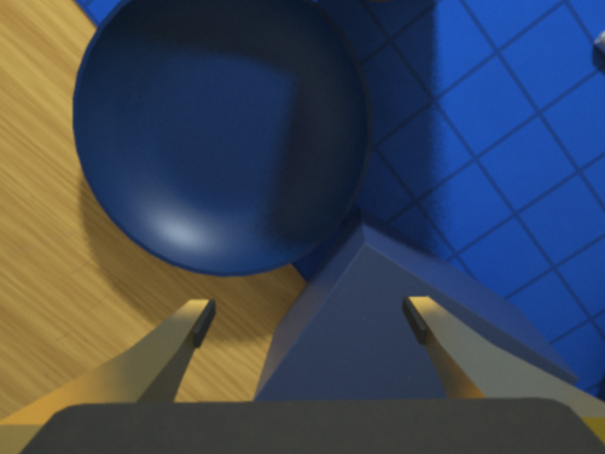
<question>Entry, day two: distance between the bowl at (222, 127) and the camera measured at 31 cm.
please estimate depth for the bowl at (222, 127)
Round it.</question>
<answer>31 cm</answer>
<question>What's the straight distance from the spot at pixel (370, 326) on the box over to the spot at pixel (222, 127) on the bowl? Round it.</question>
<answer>approximately 16 cm</answer>
